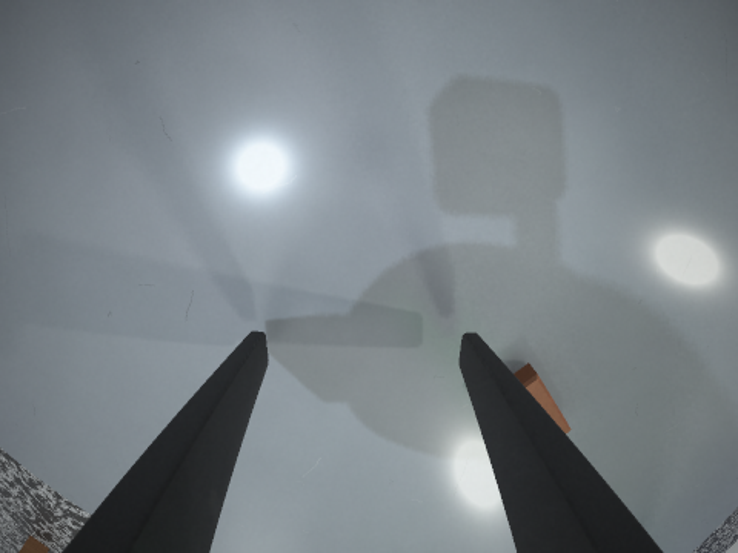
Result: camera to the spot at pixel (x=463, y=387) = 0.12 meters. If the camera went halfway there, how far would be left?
0.06 meters
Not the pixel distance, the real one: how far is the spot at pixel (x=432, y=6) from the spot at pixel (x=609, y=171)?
0.072 meters
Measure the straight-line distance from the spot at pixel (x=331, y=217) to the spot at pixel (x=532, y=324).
0.071 meters
